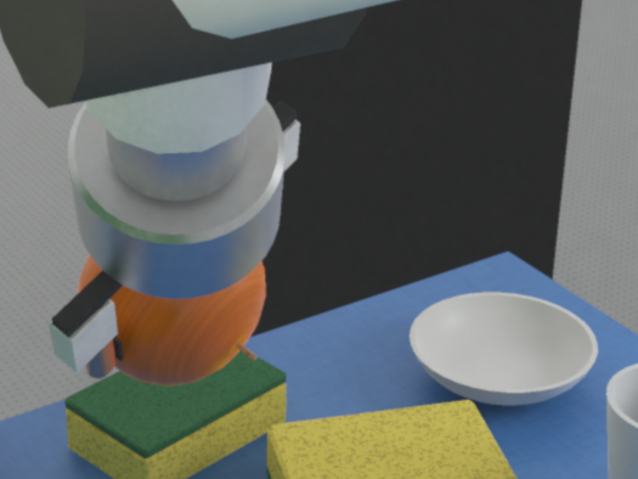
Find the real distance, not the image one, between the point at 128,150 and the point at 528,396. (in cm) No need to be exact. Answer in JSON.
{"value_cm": 39}
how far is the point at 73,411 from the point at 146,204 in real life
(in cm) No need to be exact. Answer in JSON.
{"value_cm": 30}
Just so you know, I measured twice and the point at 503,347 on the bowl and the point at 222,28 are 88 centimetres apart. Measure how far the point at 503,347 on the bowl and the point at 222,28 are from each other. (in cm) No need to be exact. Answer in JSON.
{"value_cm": 88}
